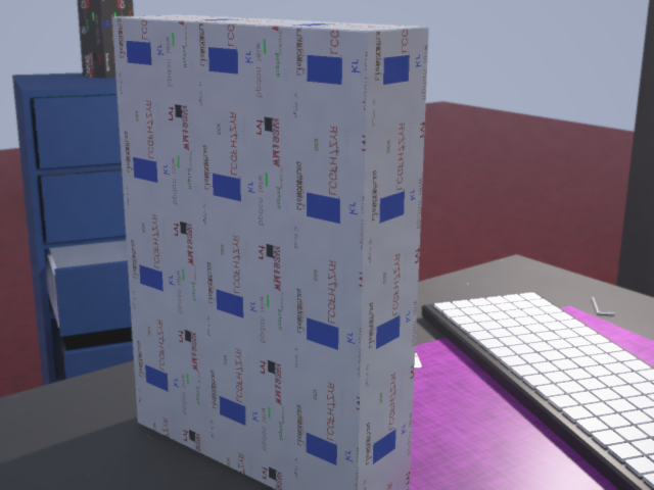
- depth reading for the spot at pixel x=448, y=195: 3874 millimeters.
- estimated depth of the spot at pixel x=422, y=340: 812 millimeters.
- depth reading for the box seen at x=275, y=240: 519 millimeters.
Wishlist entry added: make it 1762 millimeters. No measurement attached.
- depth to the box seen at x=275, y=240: 519 millimeters.
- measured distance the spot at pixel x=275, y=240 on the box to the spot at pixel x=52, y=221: 1210 millimeters.
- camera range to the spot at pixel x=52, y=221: 1627 millimeters.
